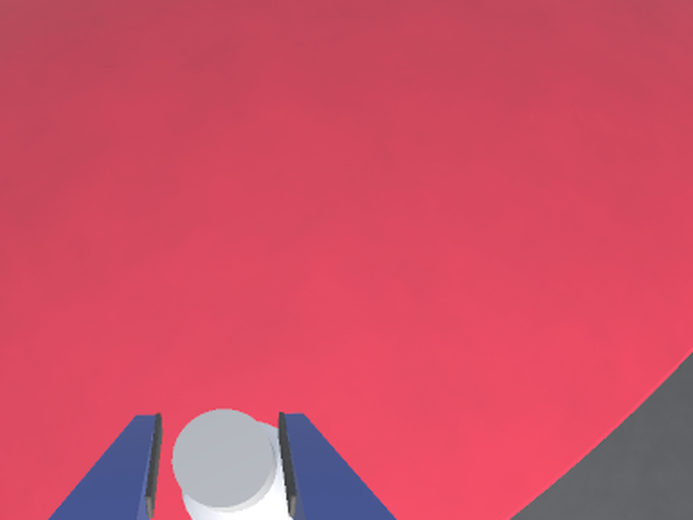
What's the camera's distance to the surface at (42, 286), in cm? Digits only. 35.6
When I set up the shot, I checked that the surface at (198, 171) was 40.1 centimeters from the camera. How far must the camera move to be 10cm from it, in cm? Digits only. 30.1
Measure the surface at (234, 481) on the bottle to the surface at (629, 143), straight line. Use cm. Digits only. 38.5
